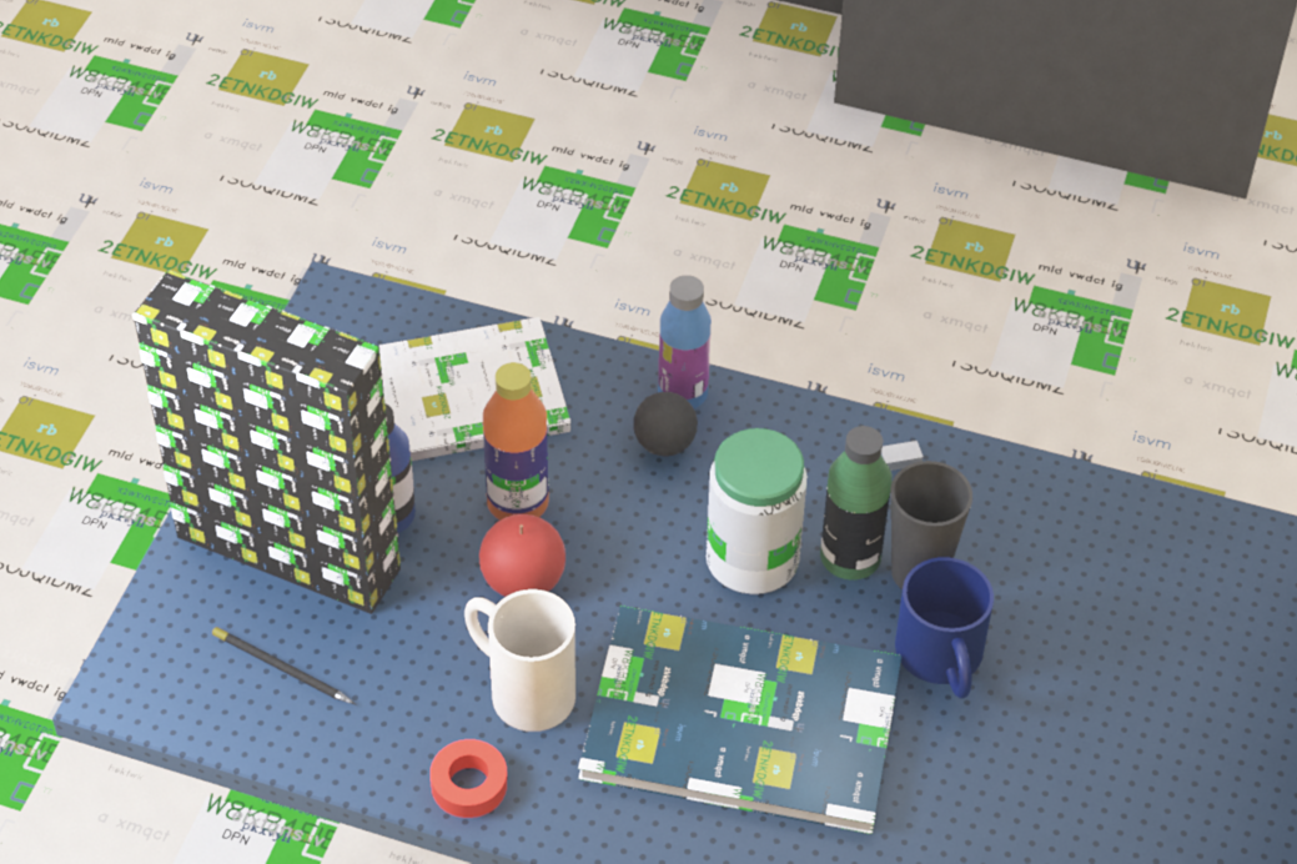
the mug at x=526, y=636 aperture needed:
7 cm
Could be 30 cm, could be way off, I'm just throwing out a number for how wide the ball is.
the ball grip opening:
6 cm
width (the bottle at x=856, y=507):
5 cm
